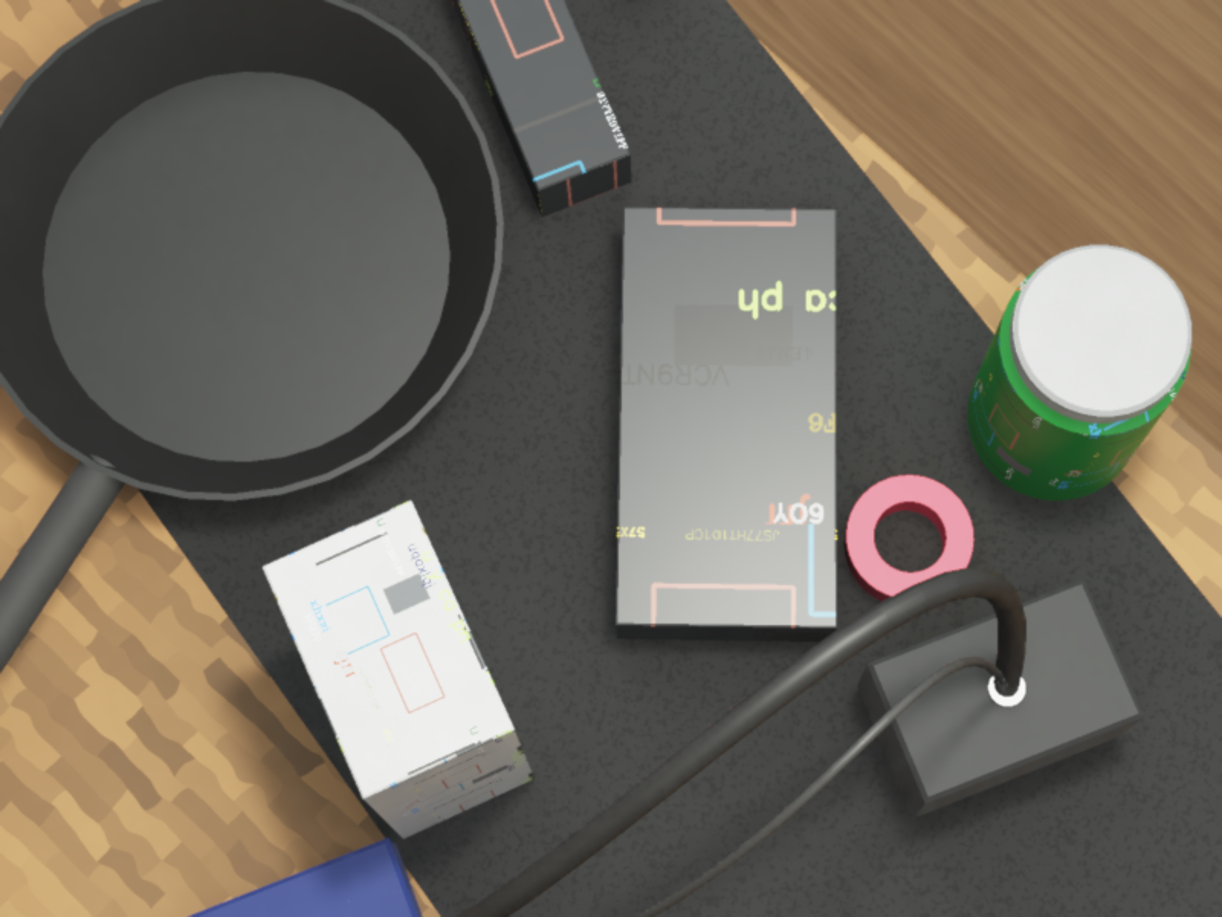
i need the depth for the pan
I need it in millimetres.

1220

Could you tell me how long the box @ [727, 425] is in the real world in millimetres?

191

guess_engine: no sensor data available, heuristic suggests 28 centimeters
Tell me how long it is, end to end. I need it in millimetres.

191

